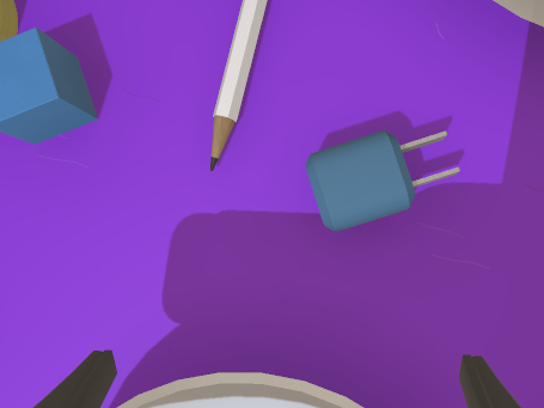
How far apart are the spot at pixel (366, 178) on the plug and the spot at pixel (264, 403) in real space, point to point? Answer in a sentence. The 3D distance between the spot at pixel (366, 178) on the plug and the spot at pixel (264, 403) comes to 7.7 cm.
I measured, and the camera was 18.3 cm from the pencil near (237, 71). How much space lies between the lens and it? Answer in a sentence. The camera is separated from the pencil near (237, 71) by 18.3 cm.
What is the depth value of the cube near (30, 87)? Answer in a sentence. In camera coordinates, the cube near (30, 87) has a depth of 17.5 cm.
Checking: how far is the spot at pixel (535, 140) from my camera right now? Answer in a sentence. The depth at the spot at pixel (535, 140) is 17.2 cm.
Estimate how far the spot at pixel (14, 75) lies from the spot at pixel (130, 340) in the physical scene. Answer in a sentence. The straight-line distance between the spot at pixel (130, 340) and the spot at pixel (14, 75) is 9.9 cm.
